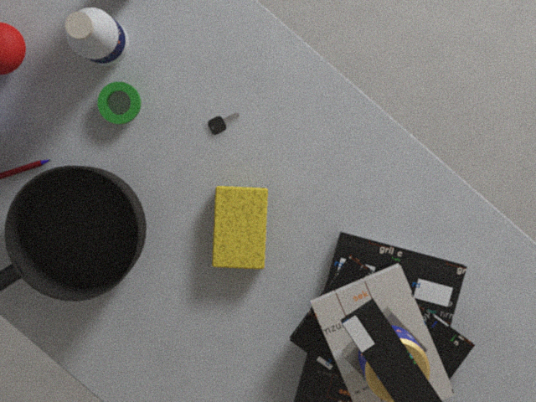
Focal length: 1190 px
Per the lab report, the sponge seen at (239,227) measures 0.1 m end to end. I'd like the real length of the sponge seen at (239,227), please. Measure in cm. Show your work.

True span = 10.0 cm, as given
There's nothing to calculate: the length is 10.0 cm.
